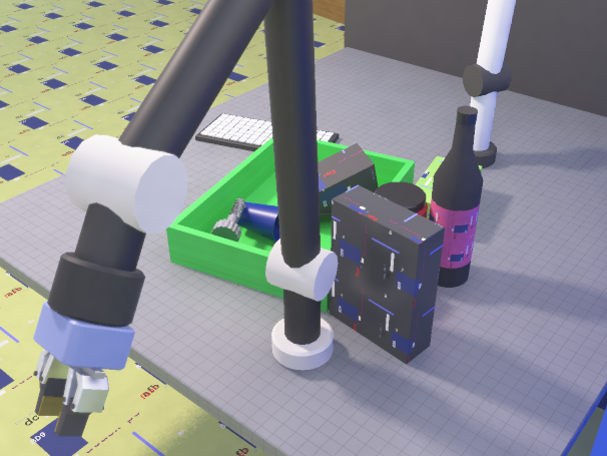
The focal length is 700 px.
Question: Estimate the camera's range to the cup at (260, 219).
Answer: ~1.239 m.

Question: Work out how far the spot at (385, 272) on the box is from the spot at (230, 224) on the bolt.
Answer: ~0.318 m.

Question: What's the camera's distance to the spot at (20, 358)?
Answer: ~2.085 m.

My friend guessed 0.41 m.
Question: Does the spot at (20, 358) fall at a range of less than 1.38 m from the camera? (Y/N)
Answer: N.

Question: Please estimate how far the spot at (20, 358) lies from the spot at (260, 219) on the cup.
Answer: ~1.204 m.

